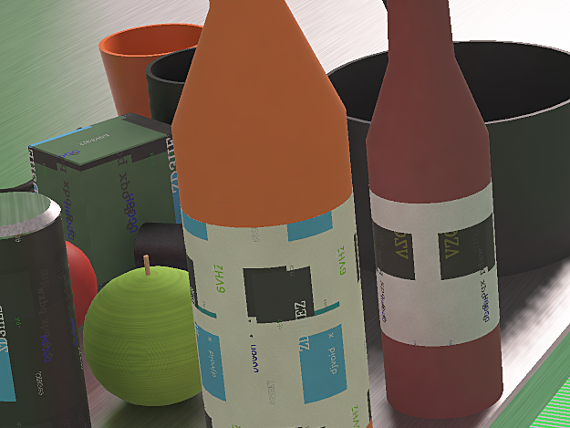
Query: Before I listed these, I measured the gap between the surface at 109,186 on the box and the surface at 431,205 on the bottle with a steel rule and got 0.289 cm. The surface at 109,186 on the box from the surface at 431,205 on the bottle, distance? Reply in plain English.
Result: That 0.289 cm doesn't fit this picture. I'd estimate 0.289 meters.
